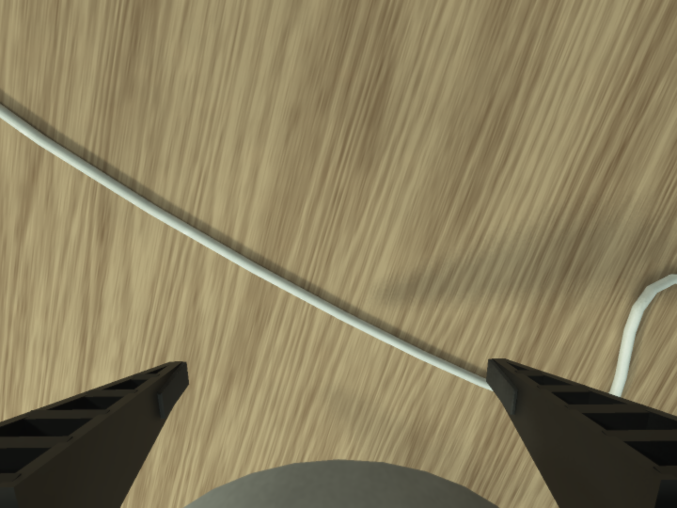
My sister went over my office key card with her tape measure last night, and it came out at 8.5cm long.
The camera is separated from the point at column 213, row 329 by 15.4cm.
